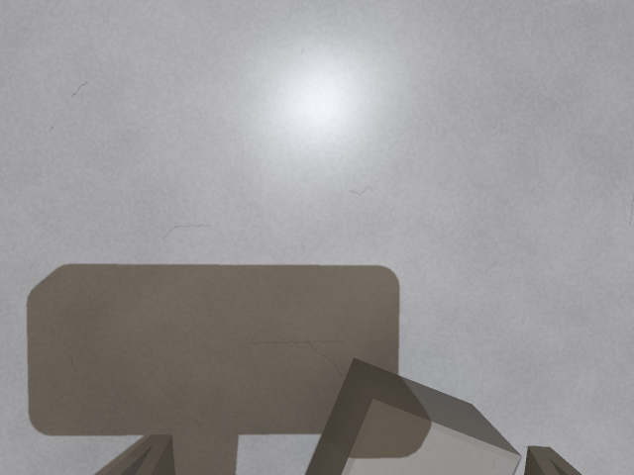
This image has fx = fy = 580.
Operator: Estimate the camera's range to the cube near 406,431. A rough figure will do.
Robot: Approximately 0.1 m.
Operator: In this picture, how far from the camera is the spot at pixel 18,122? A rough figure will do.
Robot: Approximately 0.12 m.
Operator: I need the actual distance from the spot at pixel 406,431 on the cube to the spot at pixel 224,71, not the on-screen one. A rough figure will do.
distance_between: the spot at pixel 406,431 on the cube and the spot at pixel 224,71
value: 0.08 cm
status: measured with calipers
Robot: I think there's been a mix-up: it looks like 0.08 m, not 0.08 cm.
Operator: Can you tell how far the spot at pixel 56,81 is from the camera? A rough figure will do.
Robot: Its depth is about 0.12 m.
